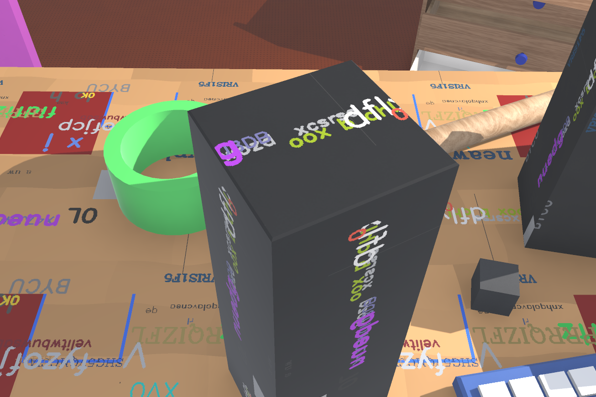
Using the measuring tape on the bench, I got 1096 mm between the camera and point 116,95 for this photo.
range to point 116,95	1096 mm
